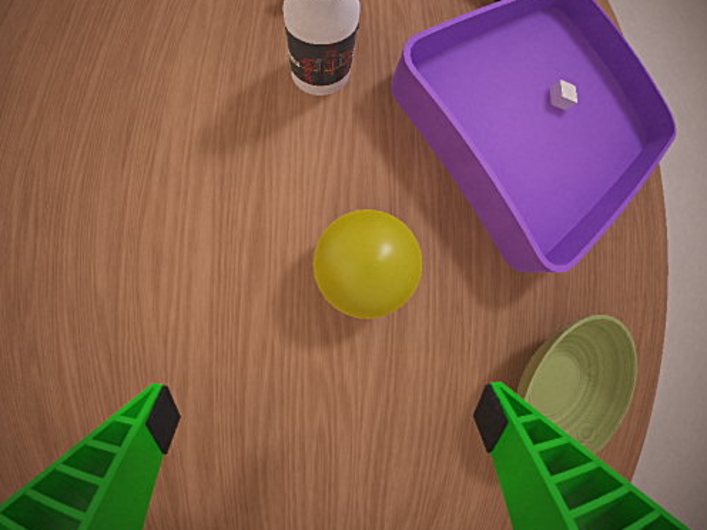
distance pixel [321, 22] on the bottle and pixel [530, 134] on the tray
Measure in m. 0.201 m
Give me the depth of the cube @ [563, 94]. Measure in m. 0.243 m
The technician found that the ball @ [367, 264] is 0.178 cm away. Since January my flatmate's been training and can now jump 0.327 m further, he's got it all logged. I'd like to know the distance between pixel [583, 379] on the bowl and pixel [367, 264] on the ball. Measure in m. 0.248 m
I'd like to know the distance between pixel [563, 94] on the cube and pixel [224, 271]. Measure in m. 0.323 m
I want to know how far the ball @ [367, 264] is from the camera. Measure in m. 0.178 cm can't be right. It looks like about 0.178 m.
